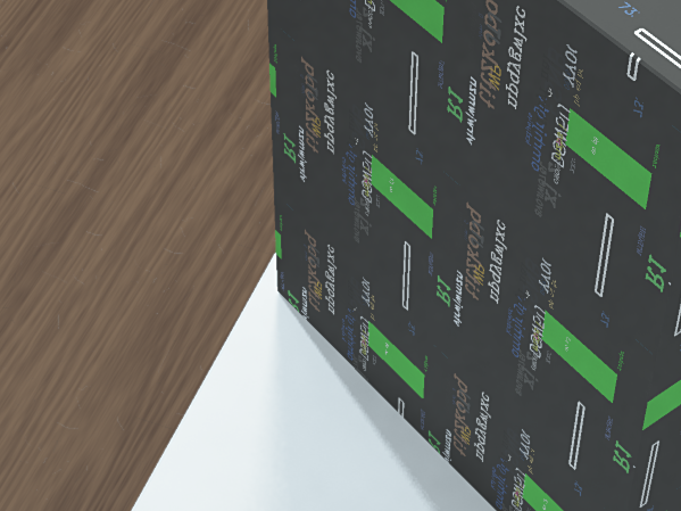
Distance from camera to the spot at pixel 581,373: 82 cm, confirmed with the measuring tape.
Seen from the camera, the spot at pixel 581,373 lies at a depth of 82 cm.
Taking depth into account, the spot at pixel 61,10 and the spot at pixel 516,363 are 218.8 cm apart.
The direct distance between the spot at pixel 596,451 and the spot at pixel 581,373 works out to 4.3 cm.
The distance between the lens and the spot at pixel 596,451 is 84.2 cm.
